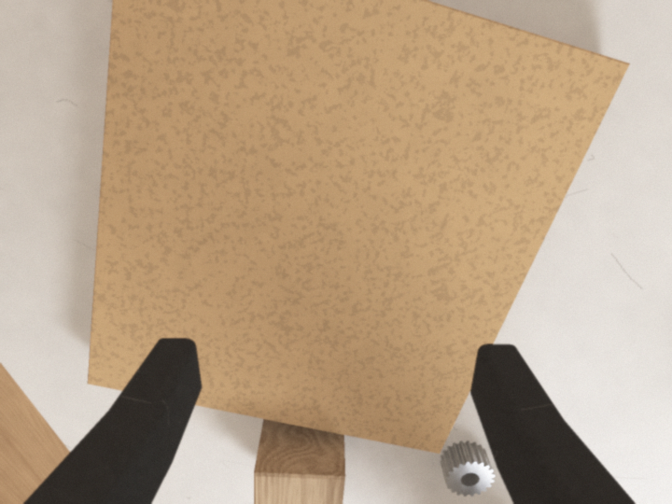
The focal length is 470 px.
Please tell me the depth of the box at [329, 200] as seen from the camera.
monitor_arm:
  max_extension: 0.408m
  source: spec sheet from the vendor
0.221m
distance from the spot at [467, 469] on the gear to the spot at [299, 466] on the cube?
0.114m
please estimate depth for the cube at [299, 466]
0.264m
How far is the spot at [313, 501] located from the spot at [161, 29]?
0.251m
